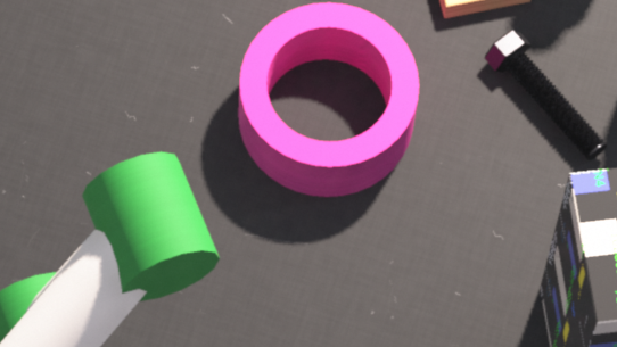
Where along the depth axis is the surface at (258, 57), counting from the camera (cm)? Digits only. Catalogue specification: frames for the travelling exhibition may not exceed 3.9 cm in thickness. 232
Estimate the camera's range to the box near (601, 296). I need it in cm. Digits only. 212
